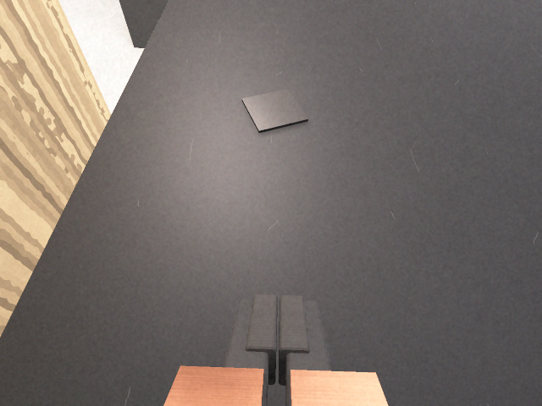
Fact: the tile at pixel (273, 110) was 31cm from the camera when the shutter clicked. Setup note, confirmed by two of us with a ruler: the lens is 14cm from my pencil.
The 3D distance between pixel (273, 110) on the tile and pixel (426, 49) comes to 22cm.
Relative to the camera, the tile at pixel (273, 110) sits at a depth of 31cm.
